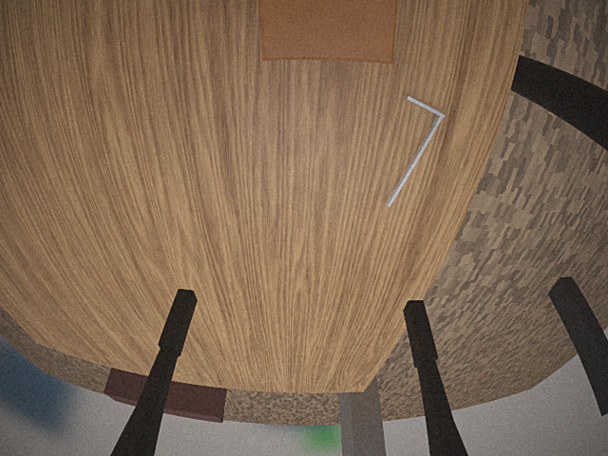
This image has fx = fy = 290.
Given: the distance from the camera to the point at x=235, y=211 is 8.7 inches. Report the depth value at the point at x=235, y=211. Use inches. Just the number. 8.7
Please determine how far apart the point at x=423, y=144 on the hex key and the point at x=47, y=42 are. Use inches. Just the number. 11
